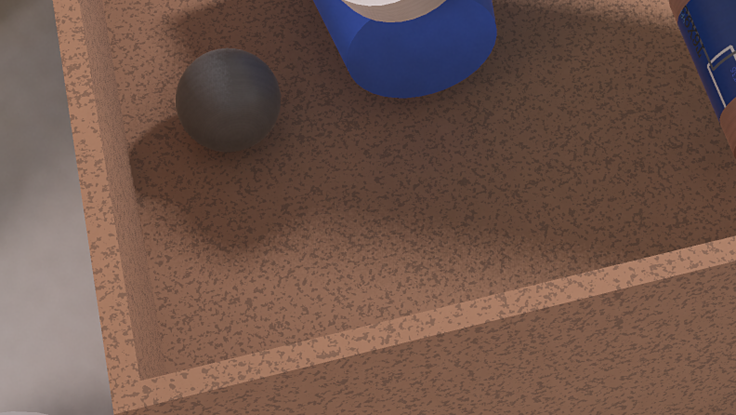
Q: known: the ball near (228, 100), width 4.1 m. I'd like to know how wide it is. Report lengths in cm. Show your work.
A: 4.1 m can't be right, so I'll go by the picture.
Distance from the camera ≈ 65.9 cm
Edges: (176, 100), (280, 100)
Apparent span = 280 - 176 = 104 px
Focal length ≈ 1620 px
Real span = distance from the camera * apparent span / focal length = 65.9 * 104 / 1620 = 4.2 cm
